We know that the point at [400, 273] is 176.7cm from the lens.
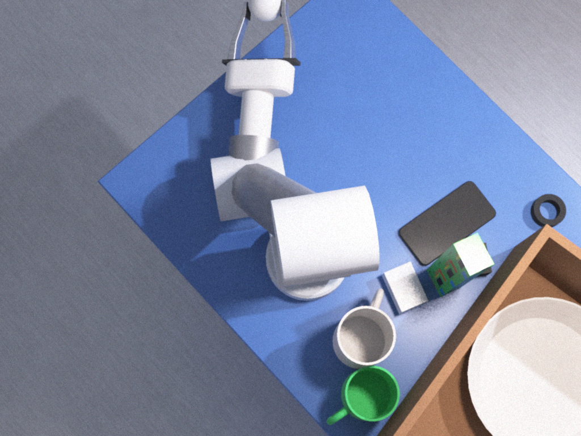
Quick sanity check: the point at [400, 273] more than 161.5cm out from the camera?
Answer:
Yep.
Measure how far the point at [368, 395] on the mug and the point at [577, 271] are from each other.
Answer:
47.3cm.
